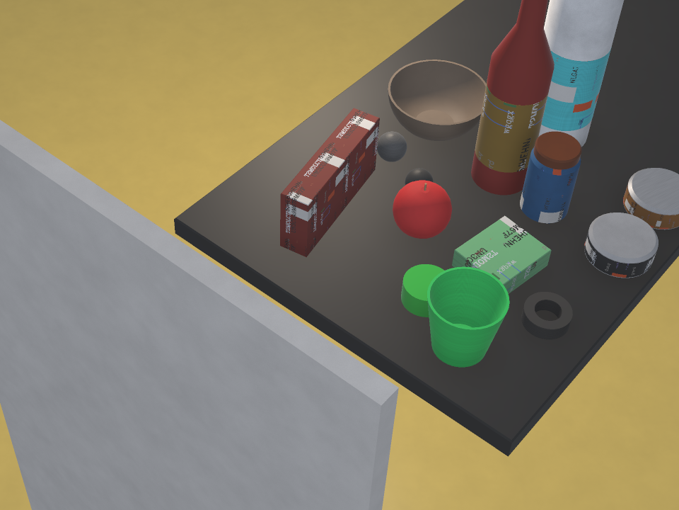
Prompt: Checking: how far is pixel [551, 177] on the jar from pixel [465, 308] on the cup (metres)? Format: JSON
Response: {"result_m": 0.2}

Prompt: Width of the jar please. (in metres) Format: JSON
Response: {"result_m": 0.06}

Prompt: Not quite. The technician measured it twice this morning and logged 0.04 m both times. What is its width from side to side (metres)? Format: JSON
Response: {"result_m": 0.04}

